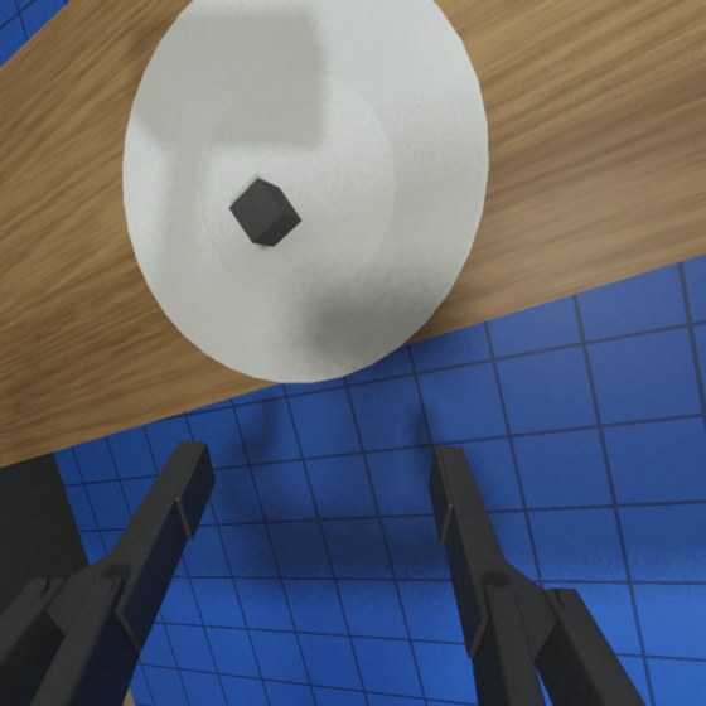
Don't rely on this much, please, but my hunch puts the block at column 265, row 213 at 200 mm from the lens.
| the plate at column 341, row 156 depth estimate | 230 mm |
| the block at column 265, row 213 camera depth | 224 mm |
